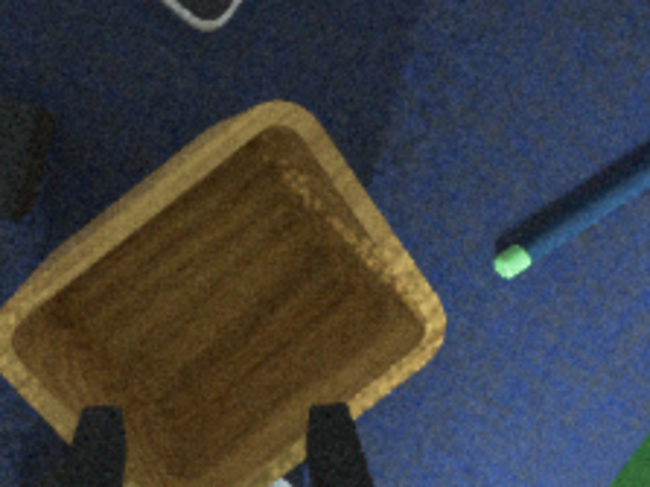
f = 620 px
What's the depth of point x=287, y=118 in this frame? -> 15.8 centimetres
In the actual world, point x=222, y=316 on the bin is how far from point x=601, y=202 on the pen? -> 16.5 centimetres
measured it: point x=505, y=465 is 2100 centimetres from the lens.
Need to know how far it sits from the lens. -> Roughly 29.8 centimetres. The 2100 centimetres figure must have the wrong number or unit.
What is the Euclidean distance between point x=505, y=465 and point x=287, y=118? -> 21.6 centimetres
